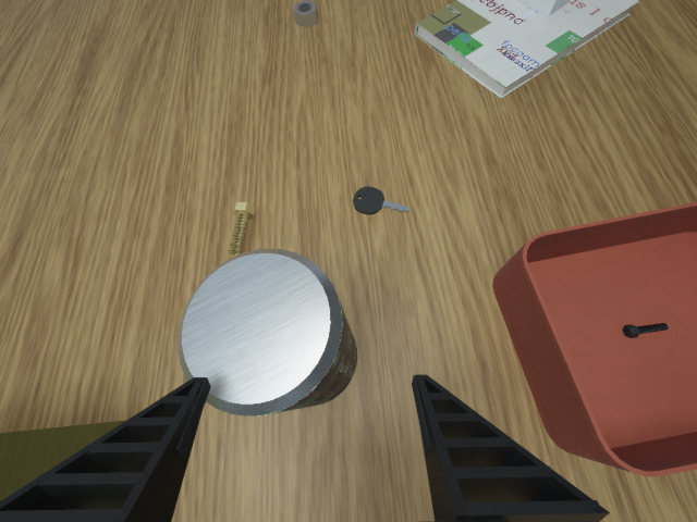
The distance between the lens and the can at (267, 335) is 4.8 inches.
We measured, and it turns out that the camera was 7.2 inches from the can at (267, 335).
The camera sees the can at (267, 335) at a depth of 7.2 inches.
